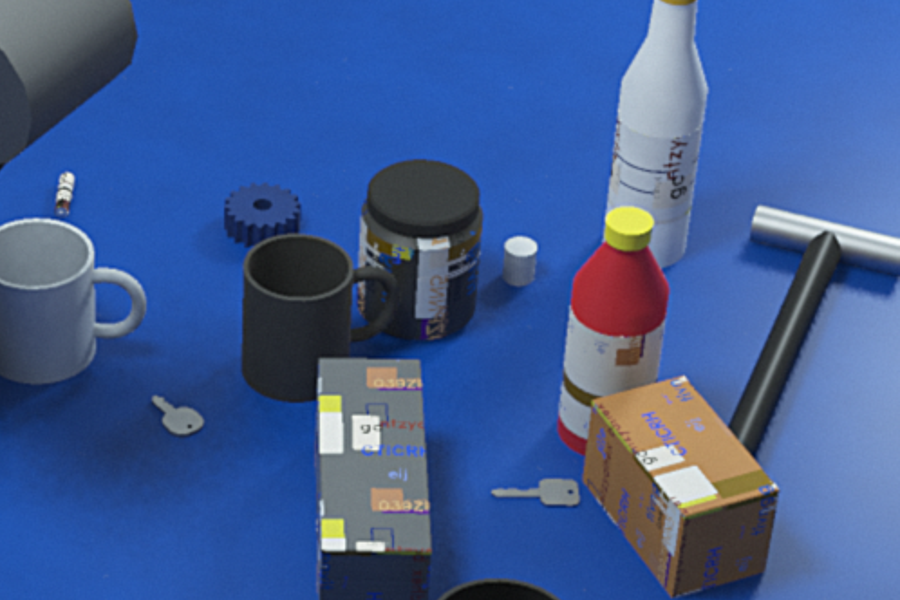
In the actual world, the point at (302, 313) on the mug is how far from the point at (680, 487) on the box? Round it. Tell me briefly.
Just about 0.3 meters.

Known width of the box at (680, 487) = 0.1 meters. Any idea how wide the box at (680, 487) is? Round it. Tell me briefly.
0.1 meters wide.

